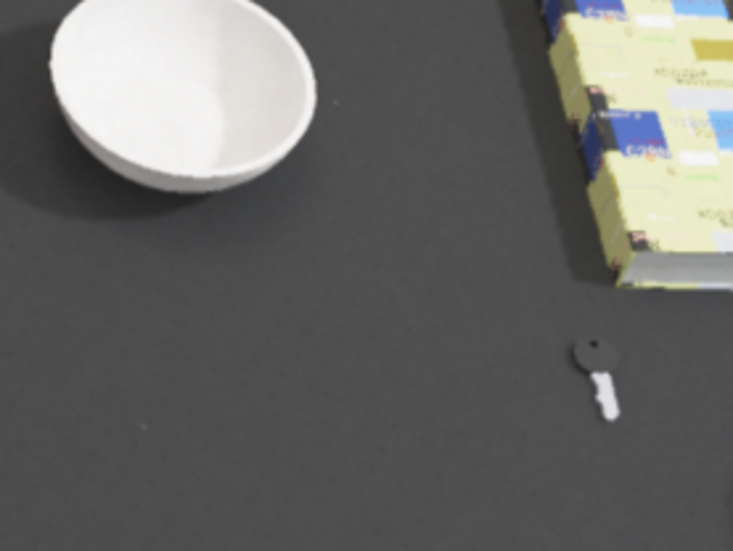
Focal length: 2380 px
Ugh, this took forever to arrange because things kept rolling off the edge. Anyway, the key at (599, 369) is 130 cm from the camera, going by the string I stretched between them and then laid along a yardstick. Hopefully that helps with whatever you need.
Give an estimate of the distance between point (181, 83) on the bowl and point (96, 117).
About 6.1 cm
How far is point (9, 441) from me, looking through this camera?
About 118.9 cm
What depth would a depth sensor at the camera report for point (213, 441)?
About 121.7 cm
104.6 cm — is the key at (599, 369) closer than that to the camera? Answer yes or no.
No
